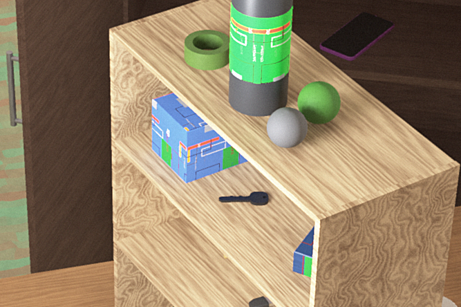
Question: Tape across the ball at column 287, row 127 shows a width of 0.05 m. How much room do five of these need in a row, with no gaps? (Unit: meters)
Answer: 0.25 m.

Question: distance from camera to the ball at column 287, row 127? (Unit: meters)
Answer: Approximately 2.16 m.

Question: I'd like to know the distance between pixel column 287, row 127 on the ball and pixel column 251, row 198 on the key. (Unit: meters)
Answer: Approximately 0.27 m.

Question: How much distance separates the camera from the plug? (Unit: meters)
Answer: Approximately 2.5 m.

